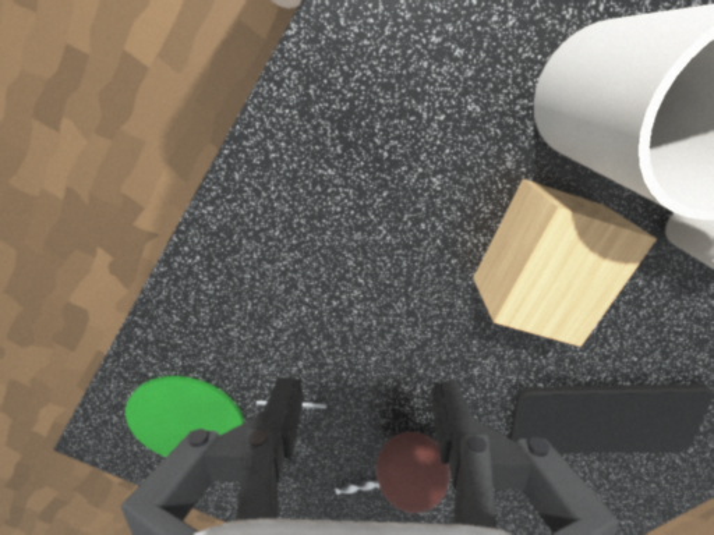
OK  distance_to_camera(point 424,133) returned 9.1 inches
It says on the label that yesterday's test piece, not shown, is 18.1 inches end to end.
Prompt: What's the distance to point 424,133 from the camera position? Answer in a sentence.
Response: No need to estimate: it's 9.1 inches.

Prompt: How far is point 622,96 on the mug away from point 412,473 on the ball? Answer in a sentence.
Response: I get 10.3 inches.

